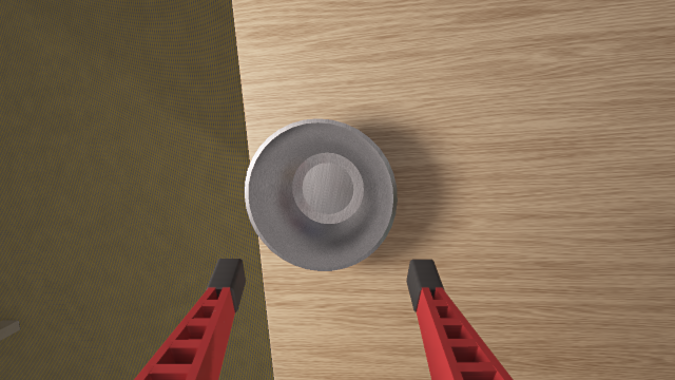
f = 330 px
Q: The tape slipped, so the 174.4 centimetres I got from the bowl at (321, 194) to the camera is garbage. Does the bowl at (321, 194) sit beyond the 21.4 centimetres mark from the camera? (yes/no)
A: Yes.
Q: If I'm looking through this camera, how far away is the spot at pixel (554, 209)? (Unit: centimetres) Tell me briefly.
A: Approximately 28 centimetres.
